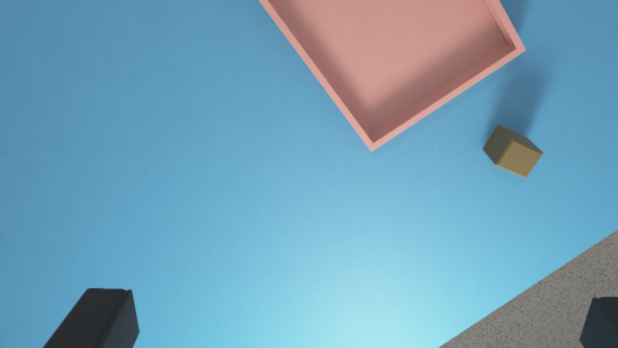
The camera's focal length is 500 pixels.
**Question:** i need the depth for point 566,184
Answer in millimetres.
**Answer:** 462 millimeters

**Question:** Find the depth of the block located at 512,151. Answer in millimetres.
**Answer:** 407 millimeters

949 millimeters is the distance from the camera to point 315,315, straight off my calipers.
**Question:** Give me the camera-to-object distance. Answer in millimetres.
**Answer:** 949 millimeters

